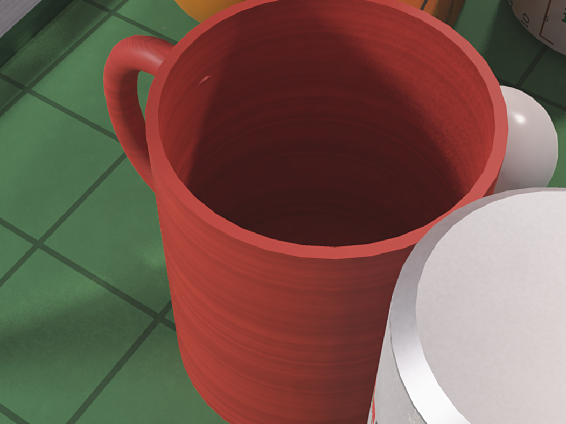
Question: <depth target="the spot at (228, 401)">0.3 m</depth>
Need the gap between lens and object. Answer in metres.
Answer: 0.3 m

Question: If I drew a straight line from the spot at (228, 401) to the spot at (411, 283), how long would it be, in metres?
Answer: 0.124 m

